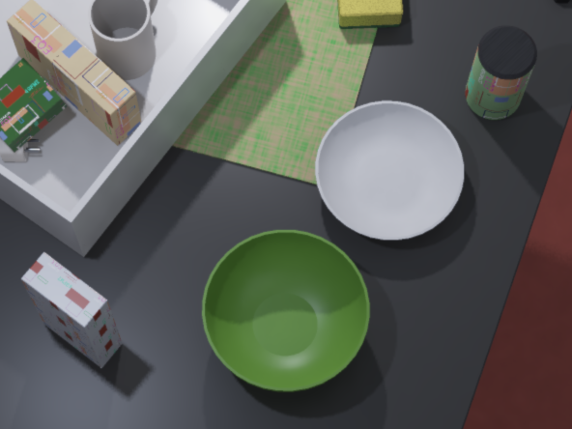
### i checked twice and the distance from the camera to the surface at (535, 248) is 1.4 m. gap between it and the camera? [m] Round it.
1.4 m

